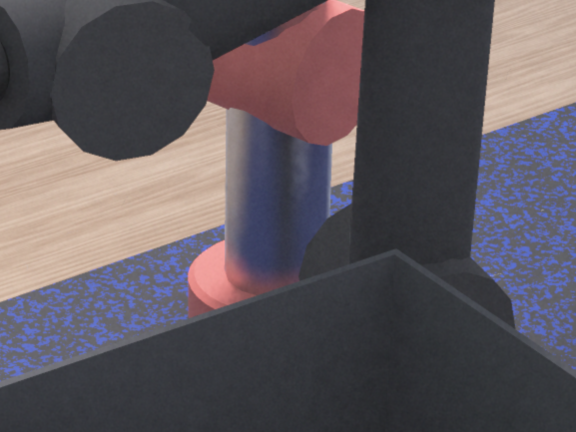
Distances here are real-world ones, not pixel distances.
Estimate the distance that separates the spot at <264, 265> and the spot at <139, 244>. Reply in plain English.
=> From the spot at <264, 265> to the spot at <139, 244> it is 1.513 metres.
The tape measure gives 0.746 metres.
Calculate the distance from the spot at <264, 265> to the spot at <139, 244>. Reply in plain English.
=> As the crow flies, the spot at <264, 265> to the spot at <139, 244> is 0.746 metres.
